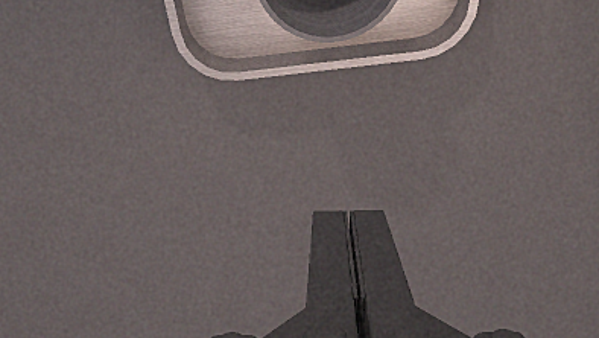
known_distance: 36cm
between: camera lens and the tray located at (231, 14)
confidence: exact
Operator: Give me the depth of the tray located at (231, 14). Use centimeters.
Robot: 36
